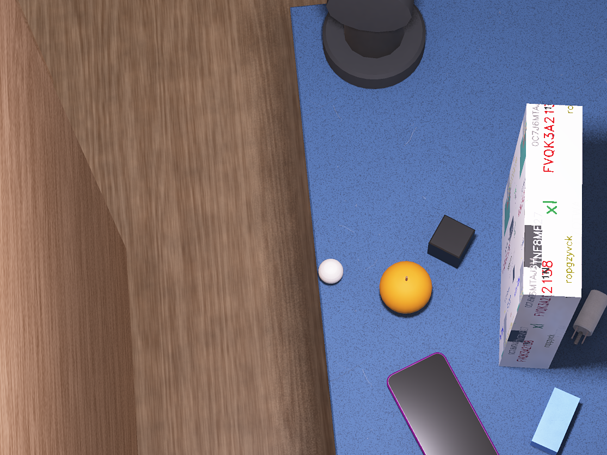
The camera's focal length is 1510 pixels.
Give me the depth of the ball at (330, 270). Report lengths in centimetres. 174 centimeters
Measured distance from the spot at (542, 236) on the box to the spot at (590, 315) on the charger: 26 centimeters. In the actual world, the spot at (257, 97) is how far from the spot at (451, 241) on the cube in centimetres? 110 centimeters
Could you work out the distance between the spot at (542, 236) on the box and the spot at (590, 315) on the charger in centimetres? 26 centimeters
